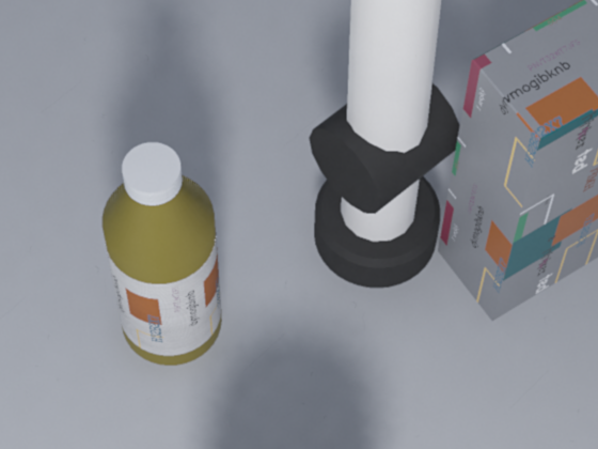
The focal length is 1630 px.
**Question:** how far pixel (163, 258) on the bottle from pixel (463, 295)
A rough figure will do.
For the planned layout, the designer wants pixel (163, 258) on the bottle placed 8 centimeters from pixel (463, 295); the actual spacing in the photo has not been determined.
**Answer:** 22 centimeters

